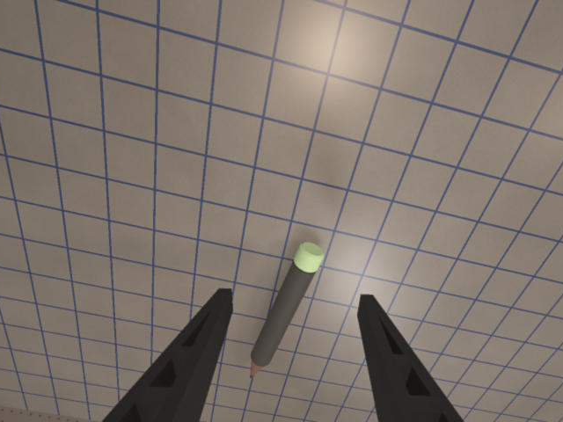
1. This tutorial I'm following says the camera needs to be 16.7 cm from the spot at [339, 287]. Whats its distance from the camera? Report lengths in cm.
14.2 cm.
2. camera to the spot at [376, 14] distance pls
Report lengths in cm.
9.3 cm.
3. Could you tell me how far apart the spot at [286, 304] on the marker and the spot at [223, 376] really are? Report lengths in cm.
8.8 cm.
